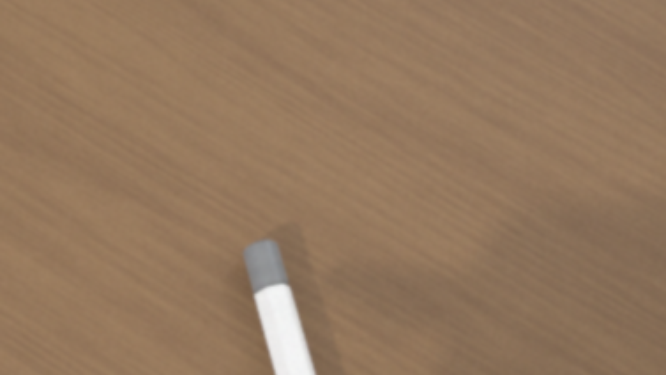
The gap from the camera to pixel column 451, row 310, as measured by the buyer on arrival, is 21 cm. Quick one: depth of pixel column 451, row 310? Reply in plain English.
The camera is separated from pixel column 451, row 310 by 21 cm.
